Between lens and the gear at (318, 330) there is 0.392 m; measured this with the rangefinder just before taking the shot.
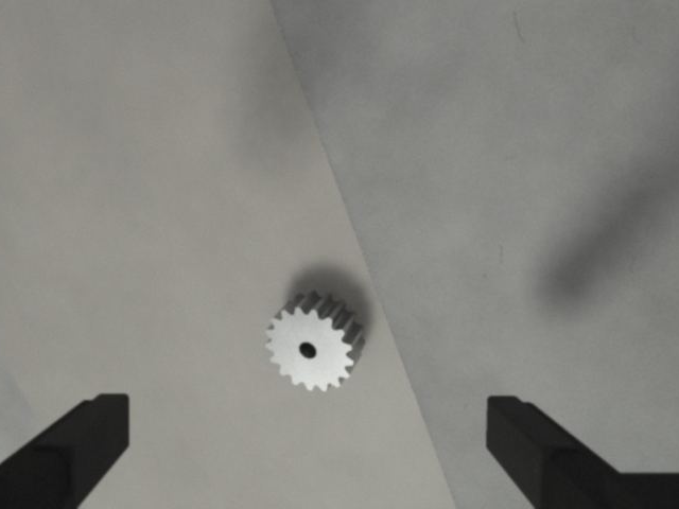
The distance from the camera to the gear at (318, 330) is 0.392 m.
